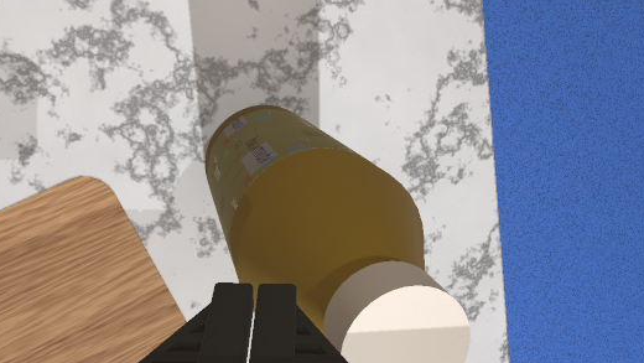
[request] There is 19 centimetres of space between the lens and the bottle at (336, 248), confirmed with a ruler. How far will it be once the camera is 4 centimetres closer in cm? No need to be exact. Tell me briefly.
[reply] It works out to 15 centimetres.
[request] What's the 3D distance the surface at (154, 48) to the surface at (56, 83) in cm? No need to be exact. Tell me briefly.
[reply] The Euclidean distance from the surface at (154, 48) to the surface at (56, 83) measures 6 centimetres.
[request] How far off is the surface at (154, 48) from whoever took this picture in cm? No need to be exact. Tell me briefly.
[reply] Measured from the camera, the surface at (154, 48) is 35 centimetres away.
